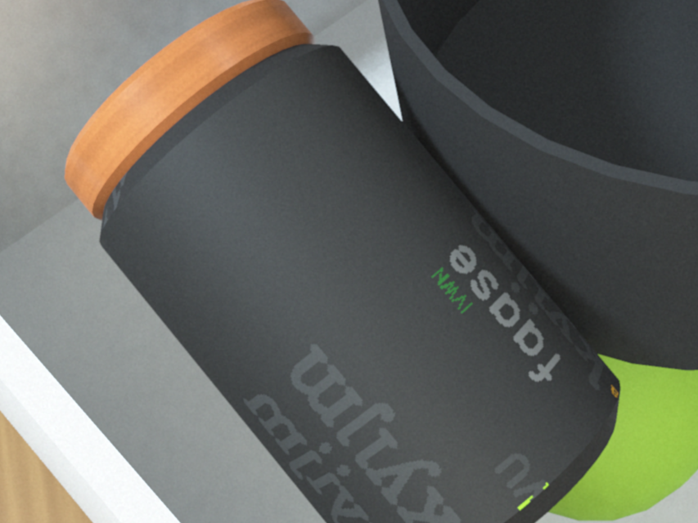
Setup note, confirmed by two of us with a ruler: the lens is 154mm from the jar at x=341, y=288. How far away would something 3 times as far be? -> 462mm
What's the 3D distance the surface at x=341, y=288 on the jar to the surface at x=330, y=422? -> 22mm
